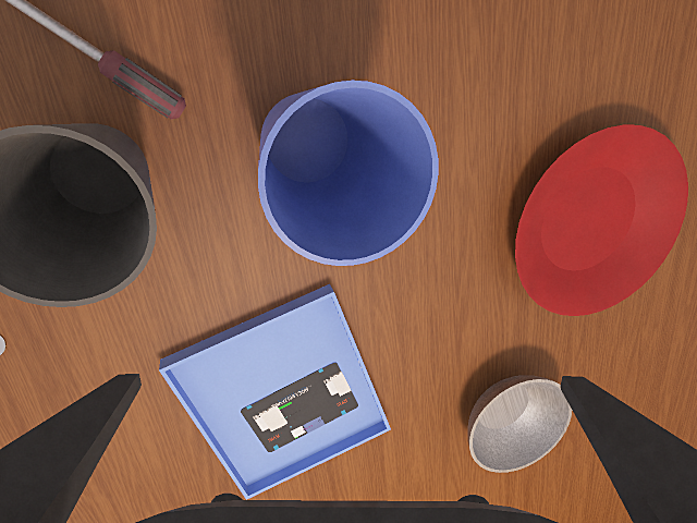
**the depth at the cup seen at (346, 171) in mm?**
Around 322 millimetres

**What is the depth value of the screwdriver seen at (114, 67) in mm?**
Around 268 millimetres

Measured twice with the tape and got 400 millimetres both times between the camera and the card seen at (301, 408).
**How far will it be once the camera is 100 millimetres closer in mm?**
300 millimetres

